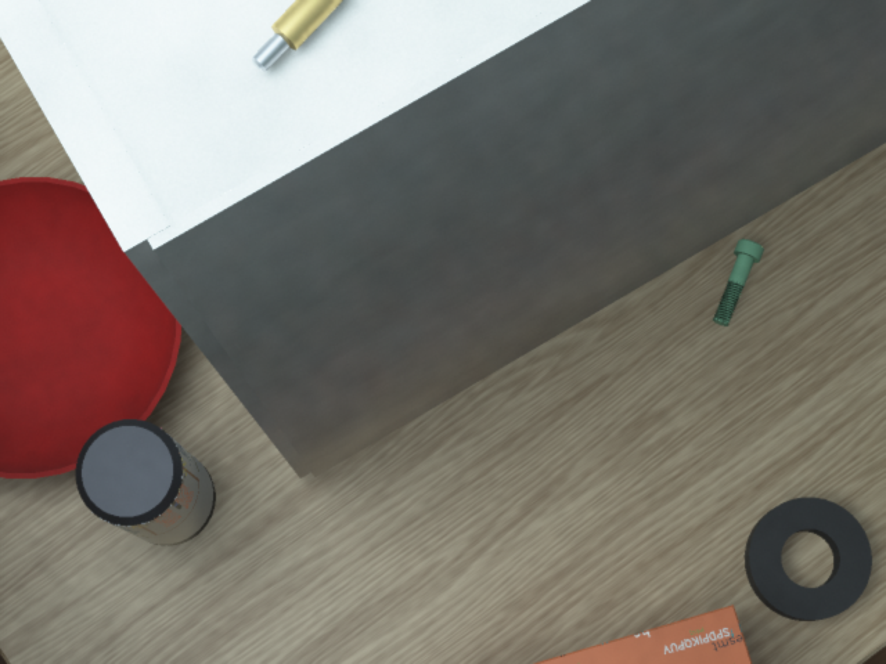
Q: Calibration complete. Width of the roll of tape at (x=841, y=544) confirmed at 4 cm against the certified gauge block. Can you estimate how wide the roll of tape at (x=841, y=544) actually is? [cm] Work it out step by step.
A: True size = 4.0 cm, as given
Answer: 4.0 cm
